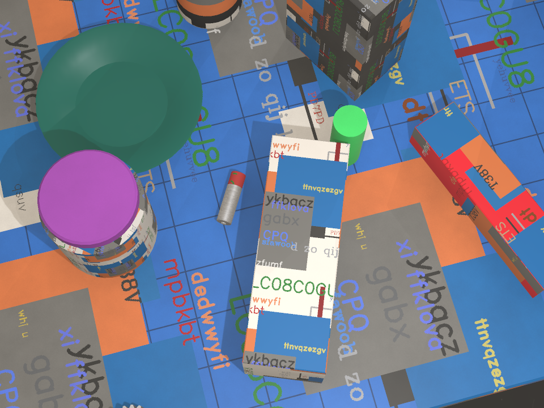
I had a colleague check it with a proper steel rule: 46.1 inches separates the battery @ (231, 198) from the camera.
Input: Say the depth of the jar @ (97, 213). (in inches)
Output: 40.4 inches
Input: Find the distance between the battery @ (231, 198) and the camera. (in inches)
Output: 46.1 inches
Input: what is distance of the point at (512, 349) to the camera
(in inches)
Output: 44.6 inches
